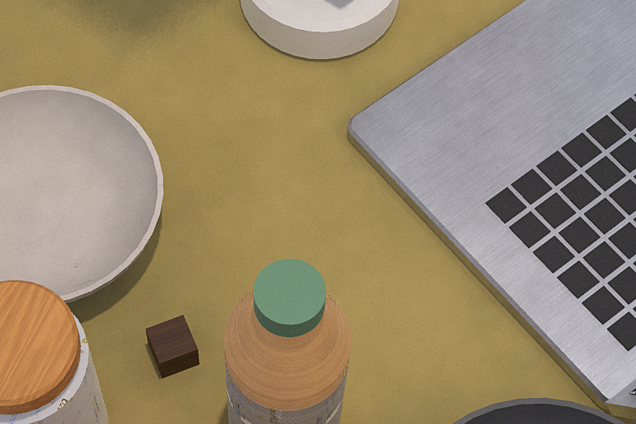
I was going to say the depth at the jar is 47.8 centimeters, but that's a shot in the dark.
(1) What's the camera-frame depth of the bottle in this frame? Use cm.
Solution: 59.9 centimeters
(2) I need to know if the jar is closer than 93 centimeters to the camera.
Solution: Yes
